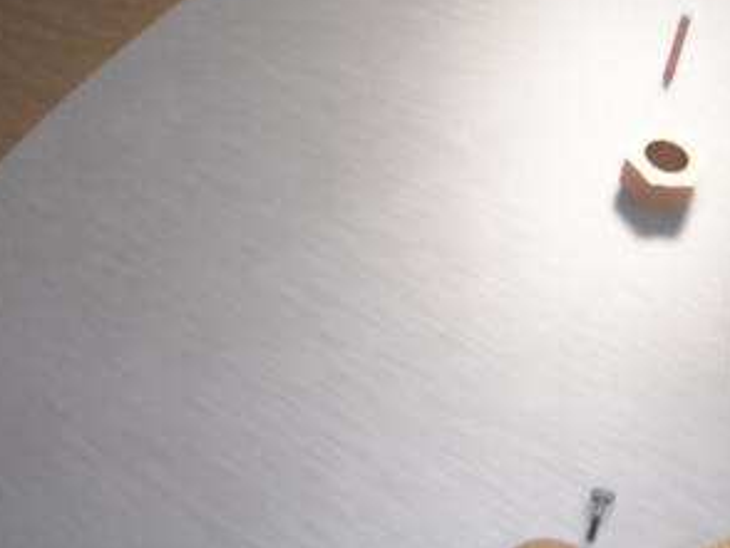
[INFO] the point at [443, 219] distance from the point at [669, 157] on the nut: 12.5 centimetres
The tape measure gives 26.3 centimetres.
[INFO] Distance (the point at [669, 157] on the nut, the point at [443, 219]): 26.3 centimetres
